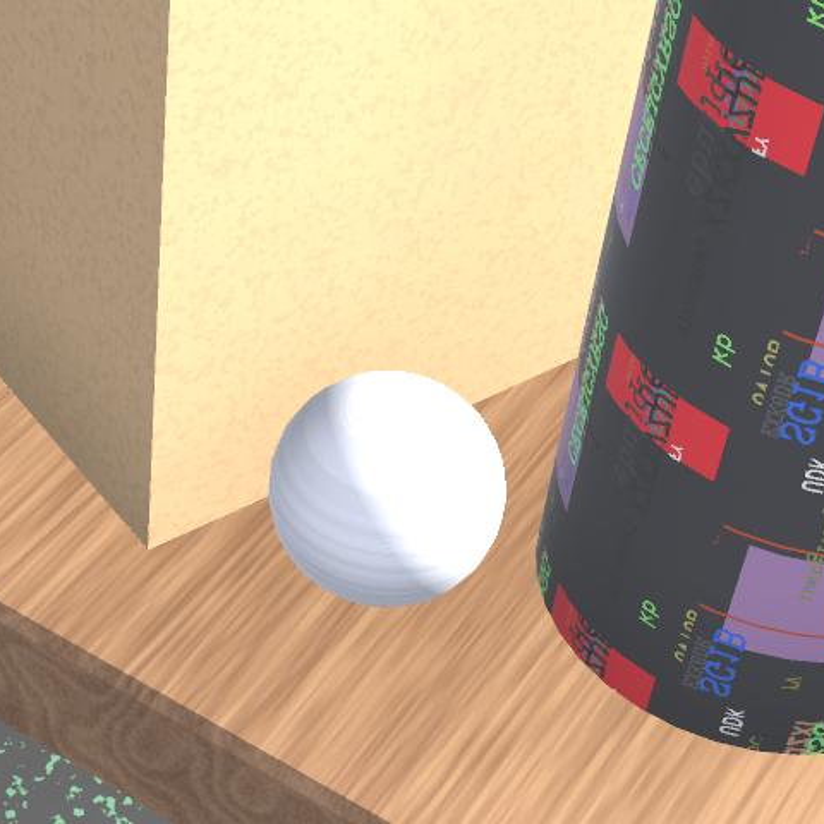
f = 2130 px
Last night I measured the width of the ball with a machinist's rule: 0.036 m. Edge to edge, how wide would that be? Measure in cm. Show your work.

Physical size: about 3.6 cm (as stated)
No estimate is needed, so the answer is 3.6 cm.
